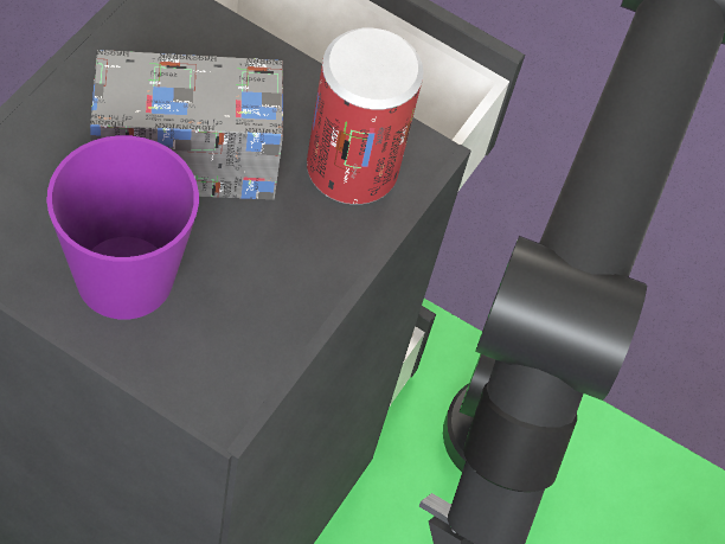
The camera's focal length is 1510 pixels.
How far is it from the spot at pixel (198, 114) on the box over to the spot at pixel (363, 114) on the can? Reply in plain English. About 11 cm, straight-line.
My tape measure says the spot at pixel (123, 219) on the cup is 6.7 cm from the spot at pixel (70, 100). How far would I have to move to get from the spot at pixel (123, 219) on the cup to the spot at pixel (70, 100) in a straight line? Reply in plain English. The answer is 6.7 cm.
